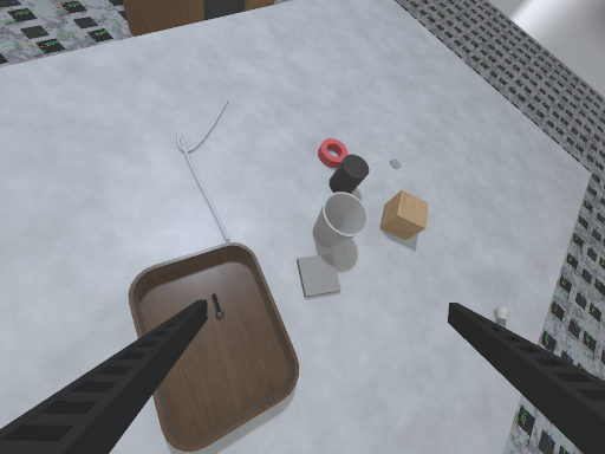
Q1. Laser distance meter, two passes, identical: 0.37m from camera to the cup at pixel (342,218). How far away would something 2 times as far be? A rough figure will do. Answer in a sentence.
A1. It works out to 0.74m.

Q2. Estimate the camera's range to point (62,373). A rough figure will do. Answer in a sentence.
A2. The depth is 0.24m.

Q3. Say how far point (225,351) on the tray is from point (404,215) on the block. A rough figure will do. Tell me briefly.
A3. Straight line: 0.28m.

